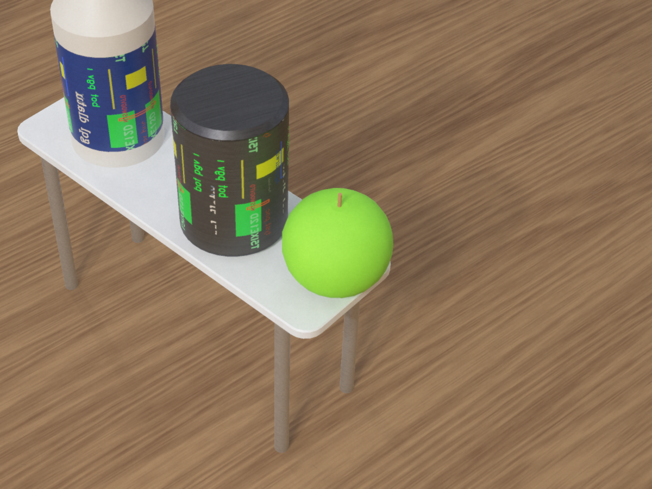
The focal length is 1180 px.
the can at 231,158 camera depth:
724 millimetres
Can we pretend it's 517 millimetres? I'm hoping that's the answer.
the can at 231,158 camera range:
724 millimetres
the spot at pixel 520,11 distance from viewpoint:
1274 millimetres
